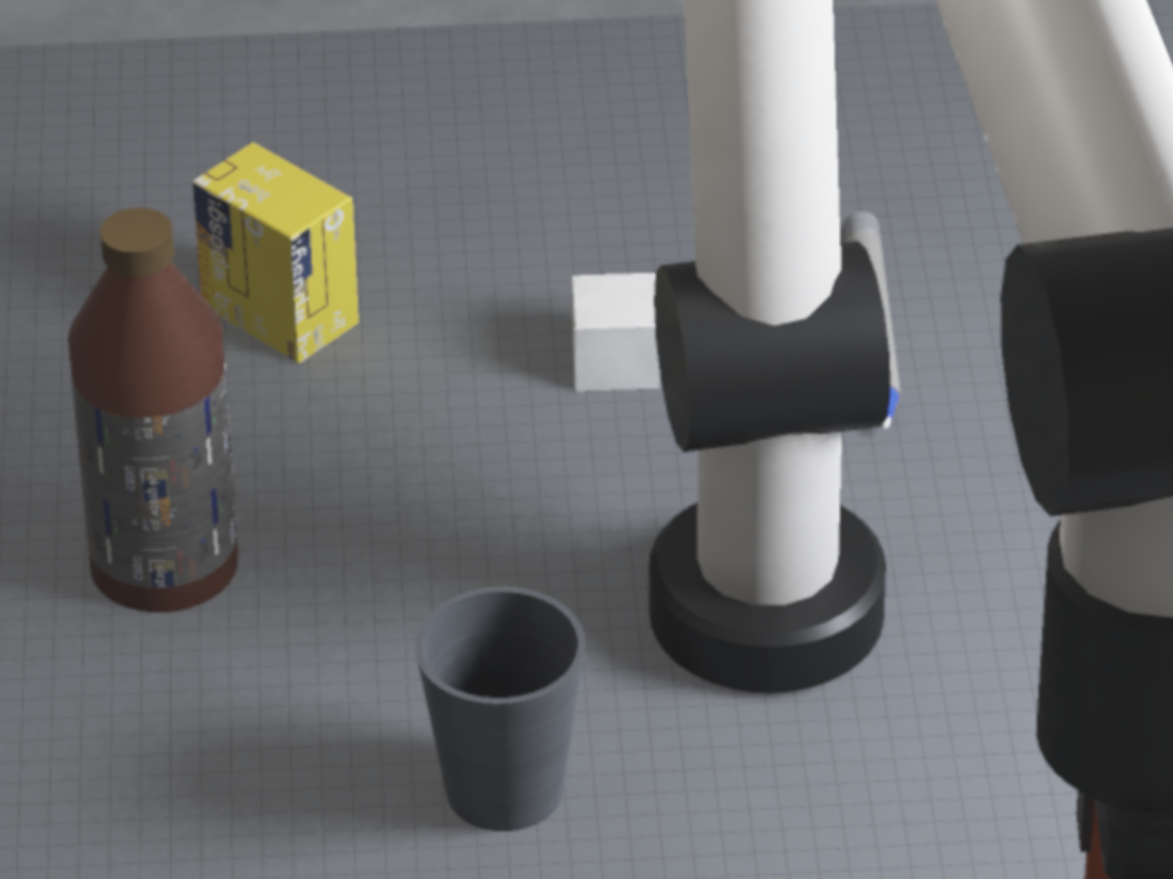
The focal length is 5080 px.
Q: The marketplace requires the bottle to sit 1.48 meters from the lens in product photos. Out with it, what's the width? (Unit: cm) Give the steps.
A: Distance from the camera ≈ 215.2 cm
Opposite edges: (74, 417), (227, 403)
Span in the image = √((227 − 74)² + (417 − 403)²) = 154 px
Actual span = distance from the camera × span in the image / focal length = 215.2 × 154 / 5080 = 6.5 cm
